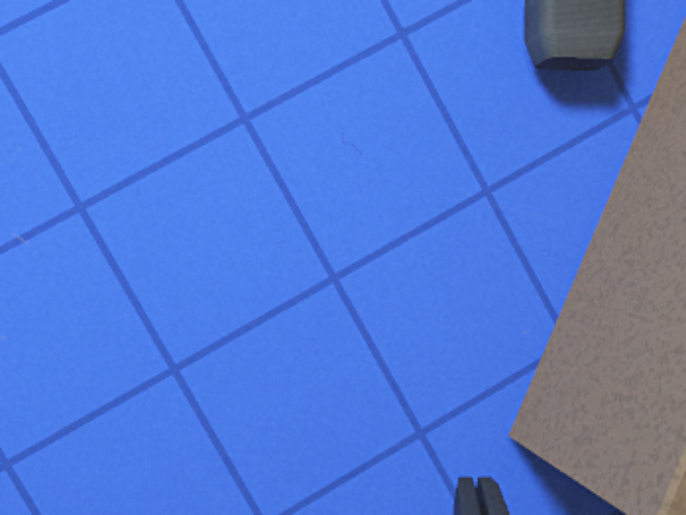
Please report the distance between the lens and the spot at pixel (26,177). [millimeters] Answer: 151 mm.
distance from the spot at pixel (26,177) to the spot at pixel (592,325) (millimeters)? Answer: 123 mm.
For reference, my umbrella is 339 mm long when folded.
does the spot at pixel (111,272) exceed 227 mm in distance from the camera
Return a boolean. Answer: False
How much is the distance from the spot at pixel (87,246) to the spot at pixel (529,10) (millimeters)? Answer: 110 mm.
